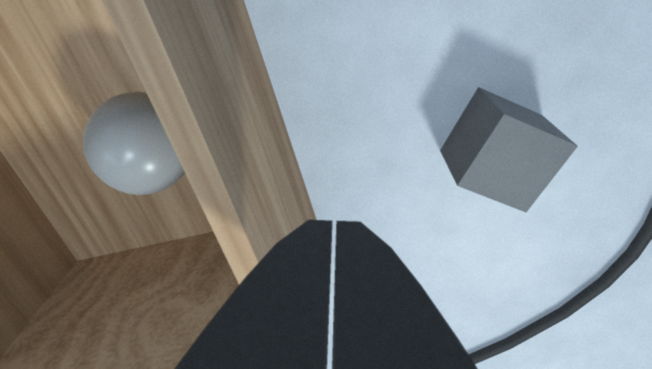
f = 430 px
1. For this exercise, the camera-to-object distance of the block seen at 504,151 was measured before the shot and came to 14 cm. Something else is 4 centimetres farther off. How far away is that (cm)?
18
